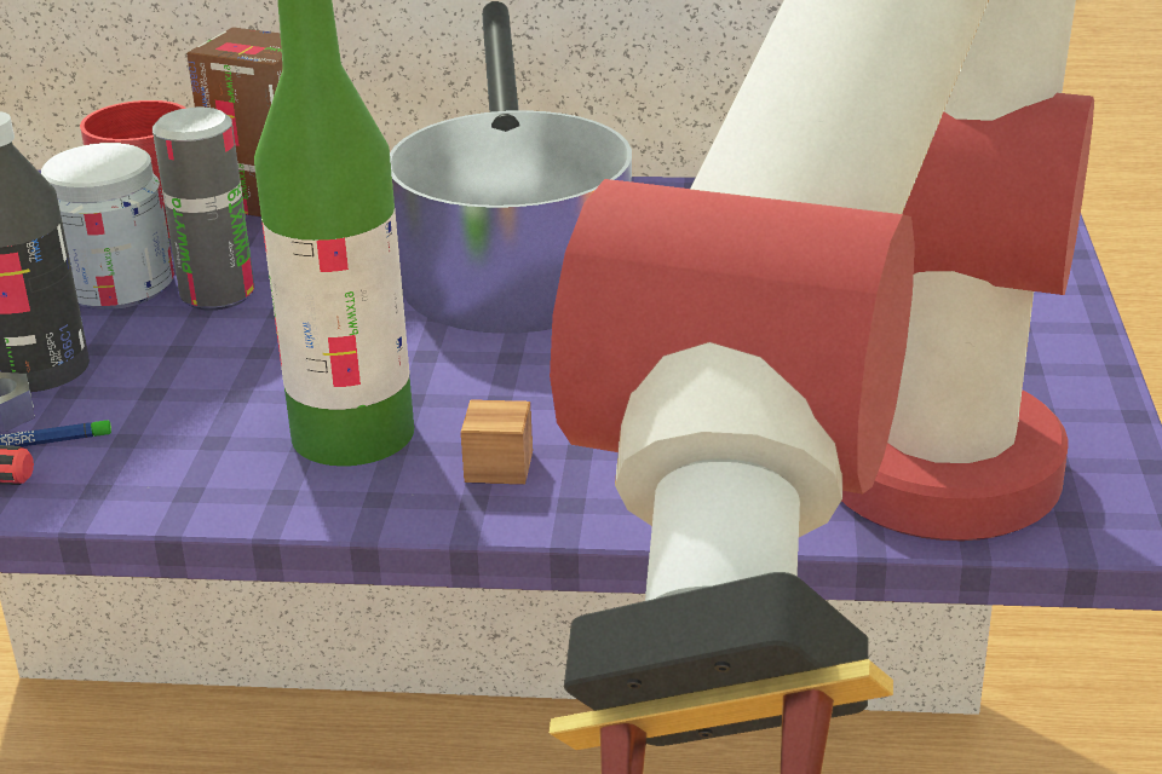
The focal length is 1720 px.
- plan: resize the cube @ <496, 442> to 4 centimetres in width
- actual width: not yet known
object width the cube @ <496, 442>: 4.1 centimetres
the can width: 5.2 centimetres
